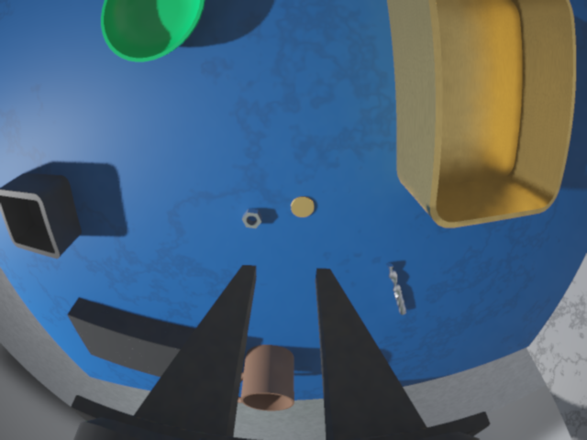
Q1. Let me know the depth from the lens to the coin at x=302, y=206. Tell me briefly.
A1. Looks like 25.3 centimetres.

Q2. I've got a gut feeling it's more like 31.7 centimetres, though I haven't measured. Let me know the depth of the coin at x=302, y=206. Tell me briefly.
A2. 25.3 centimetres, roughly.

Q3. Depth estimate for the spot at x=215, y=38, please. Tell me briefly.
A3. I'd say 17.7 centimetres.

